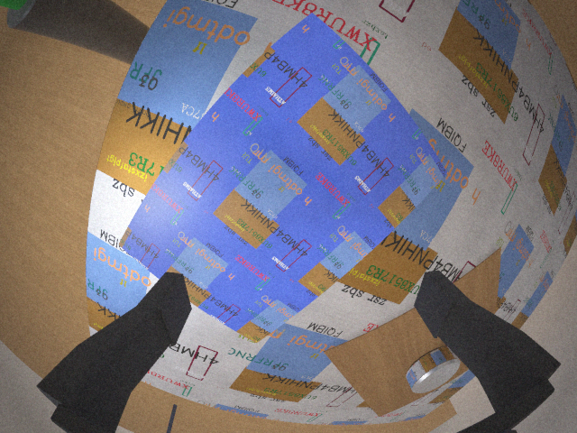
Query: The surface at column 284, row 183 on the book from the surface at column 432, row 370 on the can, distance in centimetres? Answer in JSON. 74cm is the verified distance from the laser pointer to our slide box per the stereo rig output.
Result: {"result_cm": 31.6}
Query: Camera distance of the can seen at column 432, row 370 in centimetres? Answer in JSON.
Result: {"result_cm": 23.8}
